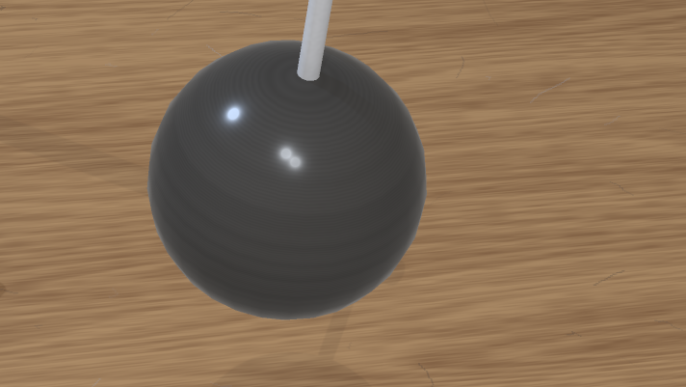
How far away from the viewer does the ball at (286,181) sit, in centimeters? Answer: 26 centimeters
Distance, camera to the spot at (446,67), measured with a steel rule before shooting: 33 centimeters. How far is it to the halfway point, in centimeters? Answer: 16.5 centimeters
